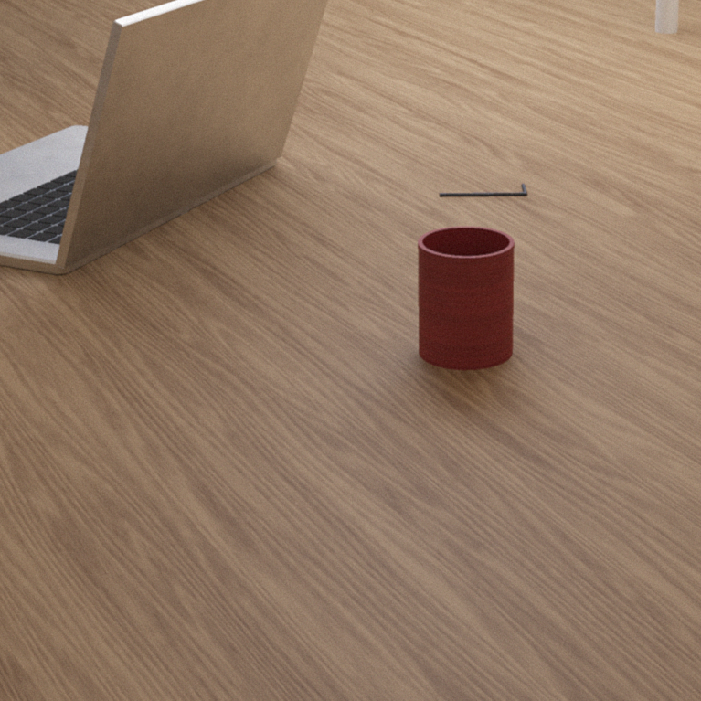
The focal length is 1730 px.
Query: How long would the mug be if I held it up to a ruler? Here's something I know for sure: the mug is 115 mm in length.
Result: 115 mm
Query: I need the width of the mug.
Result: 70 mm
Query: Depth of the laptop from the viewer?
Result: 1496 mm
